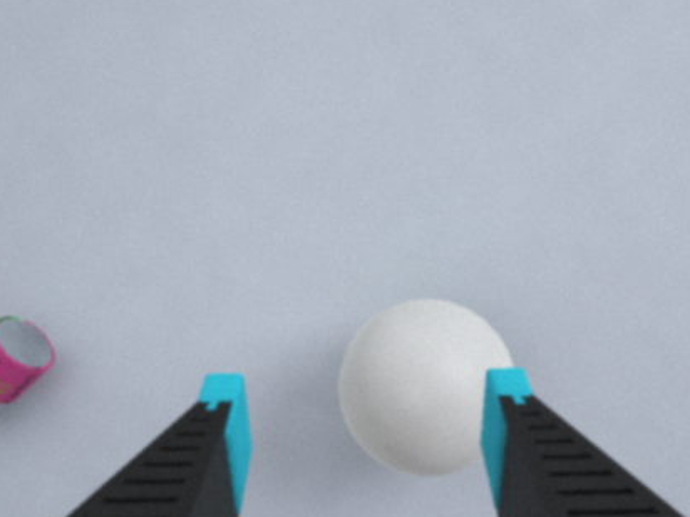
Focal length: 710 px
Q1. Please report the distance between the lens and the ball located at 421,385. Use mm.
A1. 237 mm

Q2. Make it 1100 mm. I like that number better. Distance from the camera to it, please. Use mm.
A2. 237 mm

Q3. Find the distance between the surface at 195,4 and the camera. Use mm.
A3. 332 mm

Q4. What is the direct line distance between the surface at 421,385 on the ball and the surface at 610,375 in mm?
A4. 92 mm

